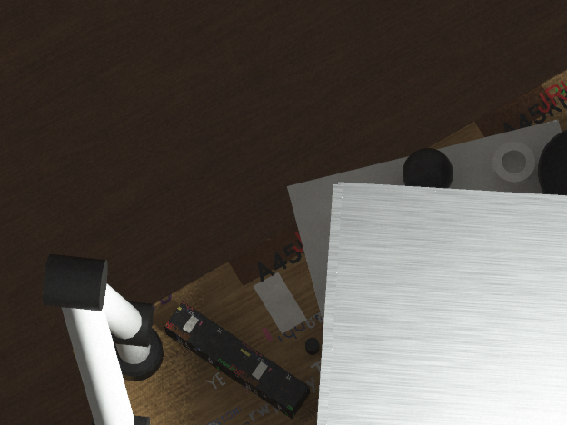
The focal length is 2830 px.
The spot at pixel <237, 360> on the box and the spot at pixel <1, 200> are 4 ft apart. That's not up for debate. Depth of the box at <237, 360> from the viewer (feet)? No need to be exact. 14 ft
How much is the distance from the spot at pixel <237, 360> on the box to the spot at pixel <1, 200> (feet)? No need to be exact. 4 ft
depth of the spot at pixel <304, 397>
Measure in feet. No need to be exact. 14 ft
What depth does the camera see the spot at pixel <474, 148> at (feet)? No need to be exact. 14 ft
